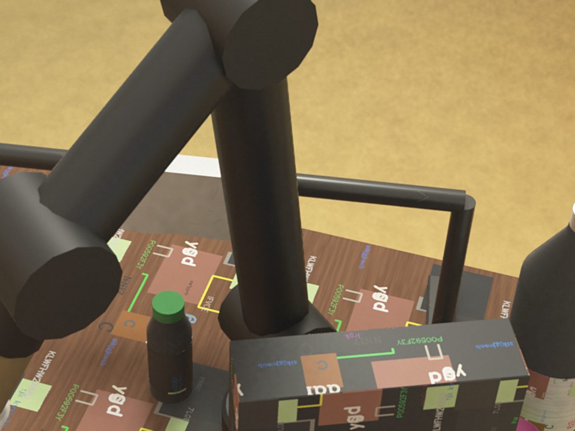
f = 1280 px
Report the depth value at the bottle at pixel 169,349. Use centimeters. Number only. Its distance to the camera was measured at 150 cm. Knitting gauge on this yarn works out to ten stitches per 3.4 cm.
150
